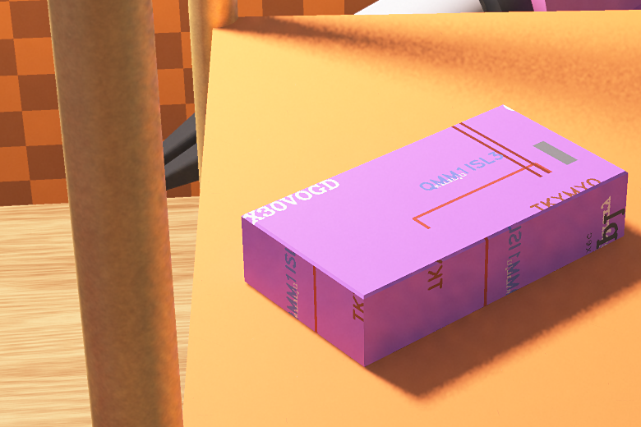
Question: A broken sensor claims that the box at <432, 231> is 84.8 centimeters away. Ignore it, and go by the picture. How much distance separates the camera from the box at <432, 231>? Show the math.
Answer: Physical size: about 12.4 cm
Endpoints: (275, 302), (607, 162)
Size in pixels = sqrt((607 - 275)^2 + (302 - 162)^2) = 360 px
Focal length: about 1910 px
Distance = focal length * physical size / size in pixels = 1910 * 12.4 / 360 = 65.8 cm
